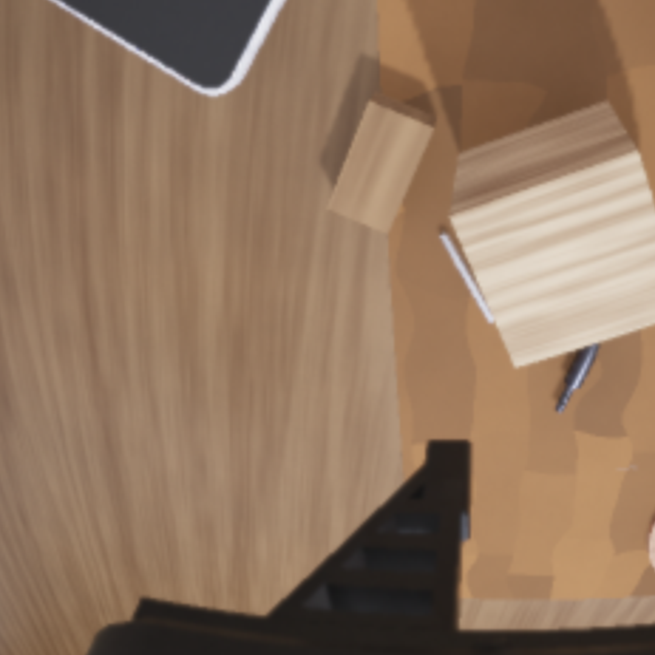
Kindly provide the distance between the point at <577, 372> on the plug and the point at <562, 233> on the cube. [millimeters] 85
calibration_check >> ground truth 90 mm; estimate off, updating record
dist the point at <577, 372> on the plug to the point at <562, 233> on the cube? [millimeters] 90
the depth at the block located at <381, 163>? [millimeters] 212
